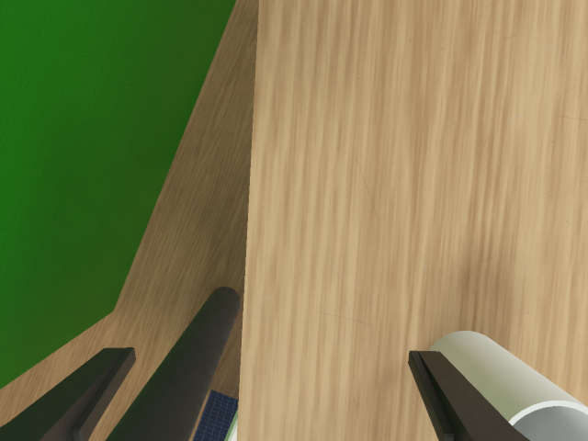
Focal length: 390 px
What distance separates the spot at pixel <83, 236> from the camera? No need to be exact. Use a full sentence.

In camera coordinates, the spot at pixel <83, 236> has a depth of 0.72 meters.

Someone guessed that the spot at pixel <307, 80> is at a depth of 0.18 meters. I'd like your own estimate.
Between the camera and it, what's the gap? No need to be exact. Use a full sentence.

Measured from the camera, the spot at pixel <307, 80> is 0.28 meters away.

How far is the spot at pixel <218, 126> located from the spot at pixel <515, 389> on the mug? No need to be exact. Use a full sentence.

Going straight from the spot at pixel <515, 389> on the mug to the spot at pixel <218, 126> covers 0.97 meters.

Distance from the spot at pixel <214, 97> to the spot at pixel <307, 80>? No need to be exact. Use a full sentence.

A string stretched from the spot at pixel <307, 80> to the spot at pixel <214, 97> would measure 0.83 meters.

